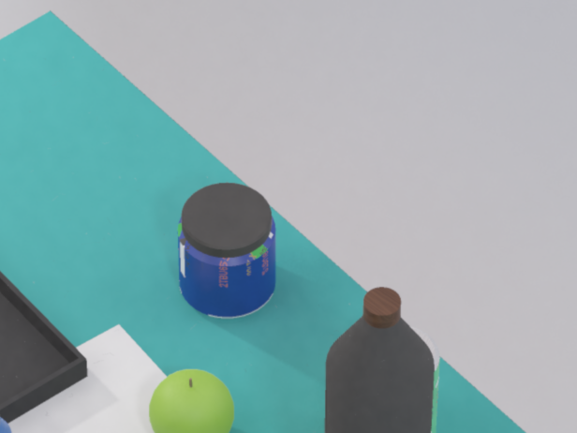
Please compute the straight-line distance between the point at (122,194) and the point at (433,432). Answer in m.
Somewhere around 0.4 m.

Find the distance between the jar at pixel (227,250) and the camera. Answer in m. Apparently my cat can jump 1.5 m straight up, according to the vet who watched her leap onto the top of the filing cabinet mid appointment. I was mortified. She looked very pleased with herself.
Its depth is about 3.2 m.

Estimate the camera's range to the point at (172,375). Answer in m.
It's 3.2 m away.

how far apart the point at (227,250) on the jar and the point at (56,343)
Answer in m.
Somewhere around 0.2 m.

